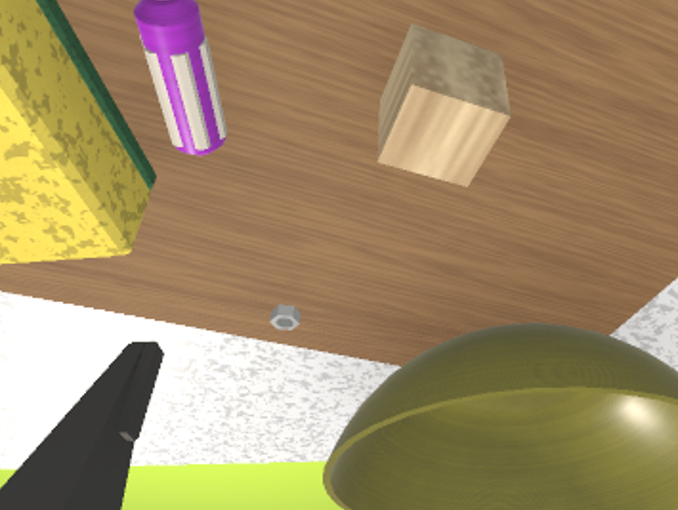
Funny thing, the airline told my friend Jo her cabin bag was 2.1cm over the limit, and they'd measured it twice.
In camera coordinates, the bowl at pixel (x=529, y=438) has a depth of 30.8cm.
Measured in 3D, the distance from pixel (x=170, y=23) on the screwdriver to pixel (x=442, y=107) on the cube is 6.1cm.
